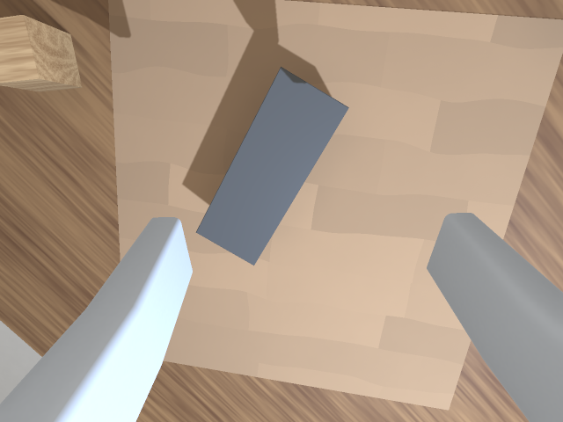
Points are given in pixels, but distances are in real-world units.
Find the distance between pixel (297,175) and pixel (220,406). ~29 cm
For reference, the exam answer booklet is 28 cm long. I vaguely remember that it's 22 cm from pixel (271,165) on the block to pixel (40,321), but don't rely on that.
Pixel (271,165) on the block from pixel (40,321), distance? ~34 cm
